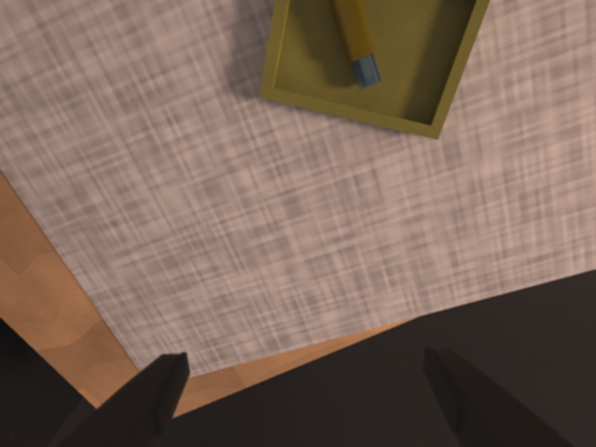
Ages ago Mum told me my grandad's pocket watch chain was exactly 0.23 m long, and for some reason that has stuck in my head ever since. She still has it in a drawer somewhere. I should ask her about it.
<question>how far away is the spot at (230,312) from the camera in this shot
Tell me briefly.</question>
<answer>0.263 m from the camera.</answer>
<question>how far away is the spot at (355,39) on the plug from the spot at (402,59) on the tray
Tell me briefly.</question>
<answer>About 0.033 m, straight-line.</answer>
